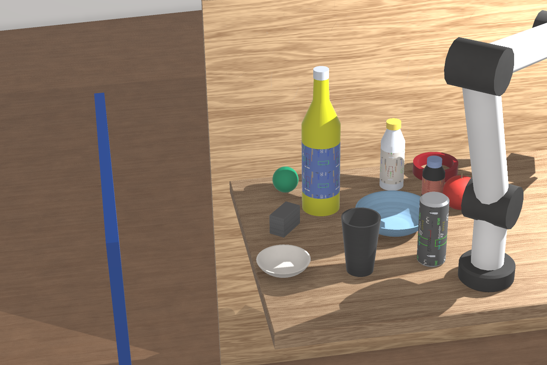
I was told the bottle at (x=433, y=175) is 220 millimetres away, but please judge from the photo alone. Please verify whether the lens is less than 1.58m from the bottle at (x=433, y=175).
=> no
